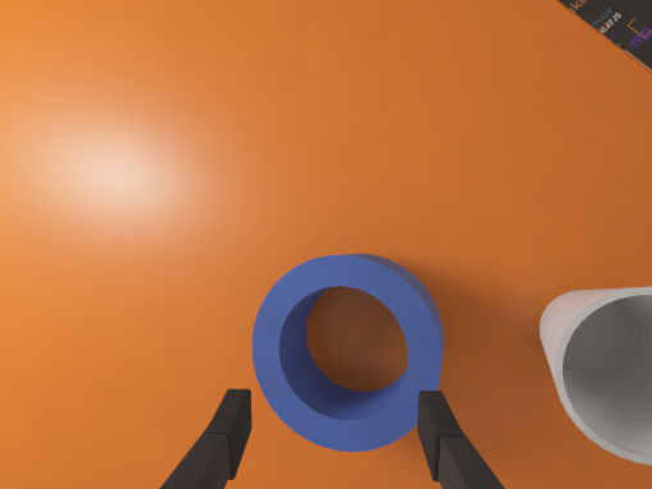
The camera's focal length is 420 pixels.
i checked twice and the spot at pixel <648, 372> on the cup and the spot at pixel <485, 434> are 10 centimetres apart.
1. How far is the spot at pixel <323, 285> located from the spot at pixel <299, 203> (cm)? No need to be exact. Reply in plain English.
8 centimetres
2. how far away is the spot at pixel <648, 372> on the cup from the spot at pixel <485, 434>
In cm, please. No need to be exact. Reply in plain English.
You said it's 10 centimetres.
